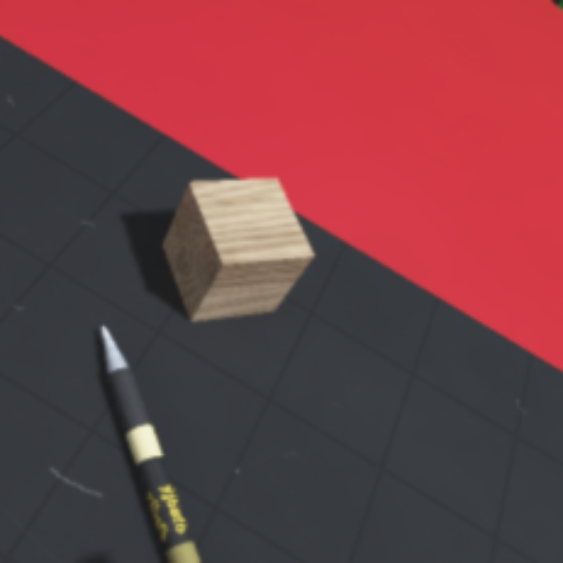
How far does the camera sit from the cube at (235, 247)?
It's 22.8 cm away.
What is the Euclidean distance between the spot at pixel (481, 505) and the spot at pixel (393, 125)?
They're about 20.3 cm apart.
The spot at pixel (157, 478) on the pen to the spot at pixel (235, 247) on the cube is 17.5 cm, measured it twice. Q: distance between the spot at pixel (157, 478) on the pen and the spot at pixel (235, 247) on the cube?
Straight line: 17.5 cm.
